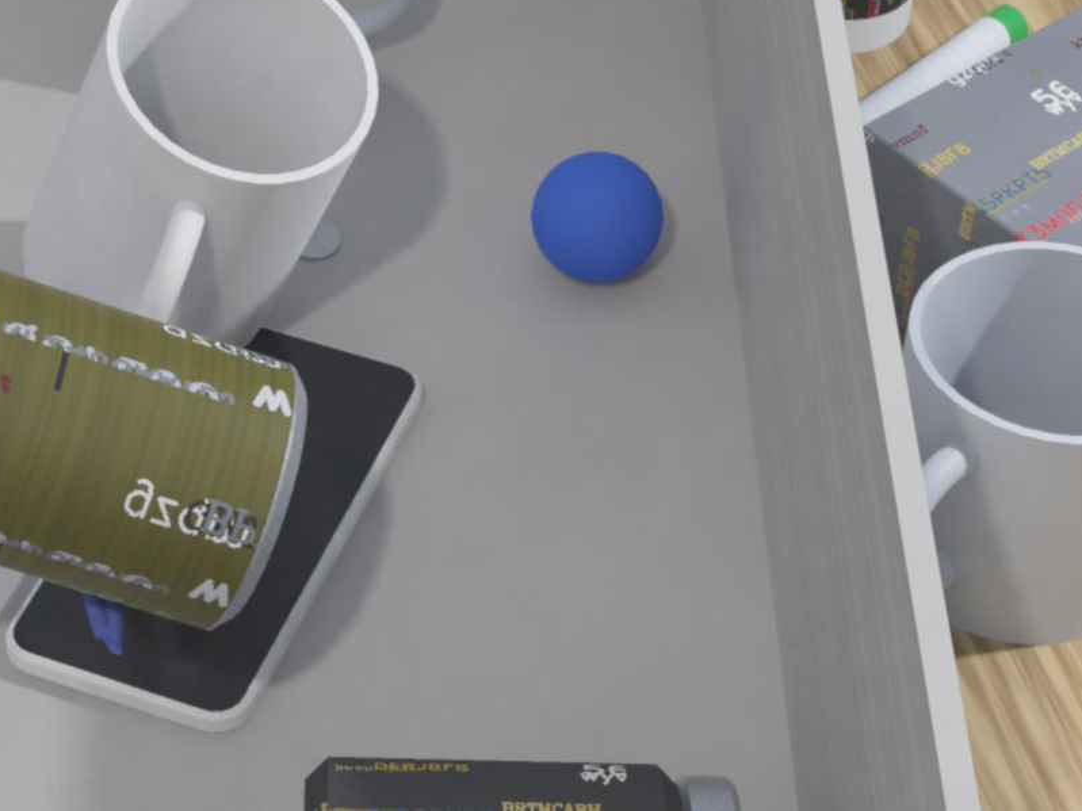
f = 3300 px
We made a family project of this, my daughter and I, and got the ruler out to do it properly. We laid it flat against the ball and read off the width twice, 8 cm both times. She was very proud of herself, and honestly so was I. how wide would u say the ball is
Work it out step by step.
True size = 8.0 cm (as stated)
So the width is 8.0 cm.
